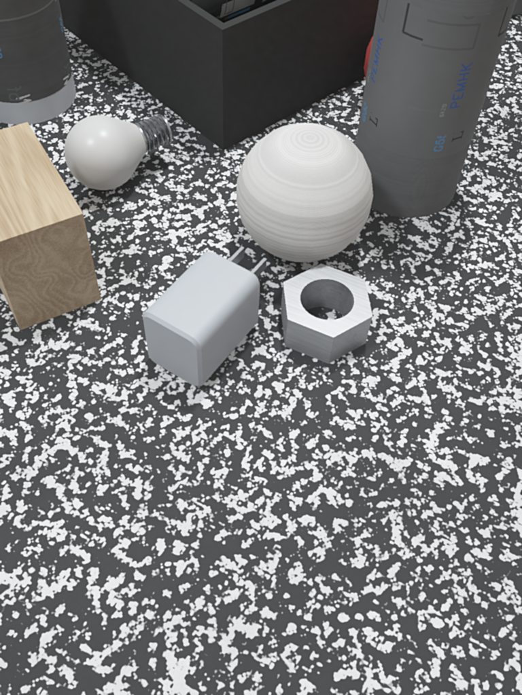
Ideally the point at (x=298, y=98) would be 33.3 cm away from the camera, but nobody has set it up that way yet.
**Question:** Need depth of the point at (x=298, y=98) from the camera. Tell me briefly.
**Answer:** 44.9 cm.

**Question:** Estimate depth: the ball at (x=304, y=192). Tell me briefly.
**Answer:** Close to 32.9 cm.

